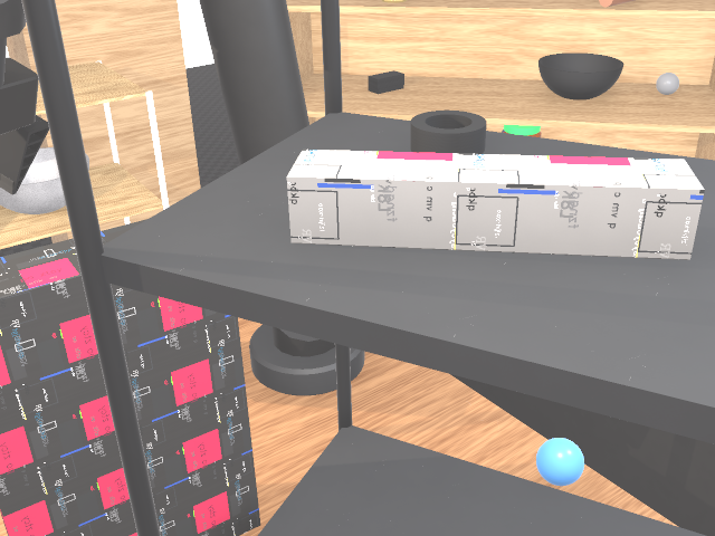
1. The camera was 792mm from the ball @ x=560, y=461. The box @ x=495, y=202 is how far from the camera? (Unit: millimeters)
442mm
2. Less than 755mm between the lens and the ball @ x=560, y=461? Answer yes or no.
No
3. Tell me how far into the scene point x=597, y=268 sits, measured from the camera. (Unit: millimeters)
437mm
